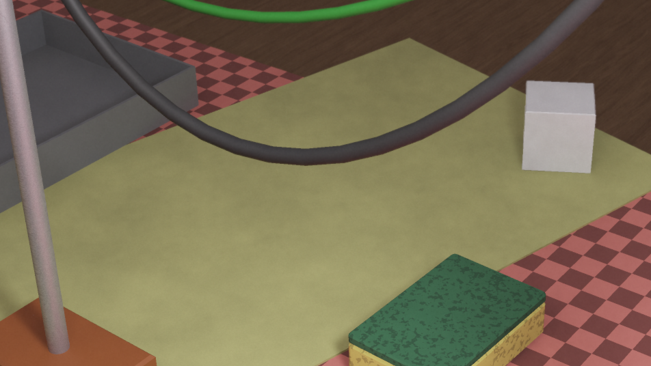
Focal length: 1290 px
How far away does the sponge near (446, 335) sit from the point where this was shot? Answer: around 72.4 centimeters
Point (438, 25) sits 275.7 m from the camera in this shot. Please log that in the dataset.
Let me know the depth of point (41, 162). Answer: around 91.6 centimeters
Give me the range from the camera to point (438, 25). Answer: About 275.7 centimeters, going by the photo. Is 275.7 m a typo?
